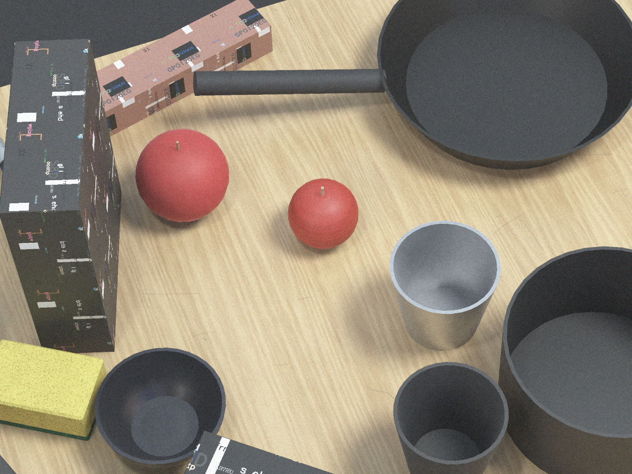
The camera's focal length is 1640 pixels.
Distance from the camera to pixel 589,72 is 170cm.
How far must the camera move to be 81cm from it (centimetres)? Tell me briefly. It works out to 89cm.
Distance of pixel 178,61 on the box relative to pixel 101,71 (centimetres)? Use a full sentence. The direct distance between pixel 178,61 on the box and pixel 101,71 works out to 8cm.
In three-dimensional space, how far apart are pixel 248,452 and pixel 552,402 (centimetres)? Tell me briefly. Measured point to point, pixel 248,452 and pixel 552,402 are 29cm apart.
